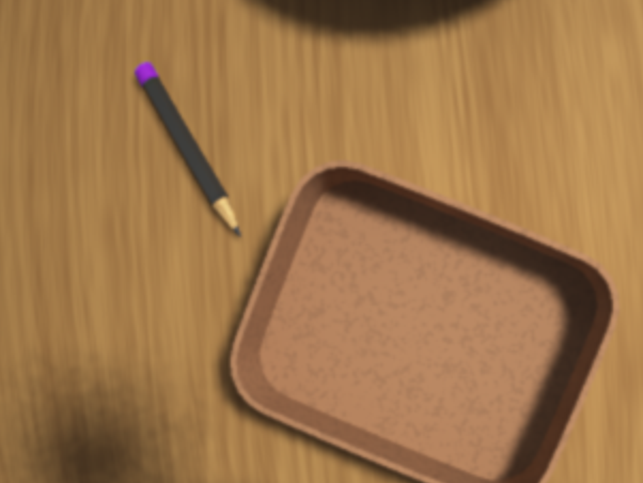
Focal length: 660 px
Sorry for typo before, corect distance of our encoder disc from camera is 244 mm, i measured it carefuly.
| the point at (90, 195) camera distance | 277 mm. |
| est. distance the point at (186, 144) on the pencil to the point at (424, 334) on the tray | 120 mm. |
